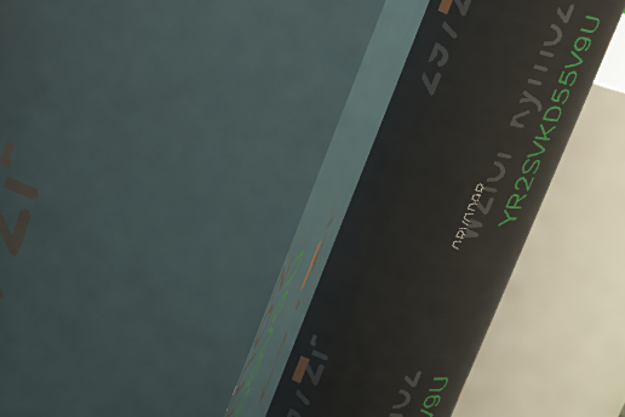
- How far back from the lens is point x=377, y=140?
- 11.7in
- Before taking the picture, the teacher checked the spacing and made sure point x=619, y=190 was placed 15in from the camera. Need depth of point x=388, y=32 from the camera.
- 9.2in
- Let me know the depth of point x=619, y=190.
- 15in
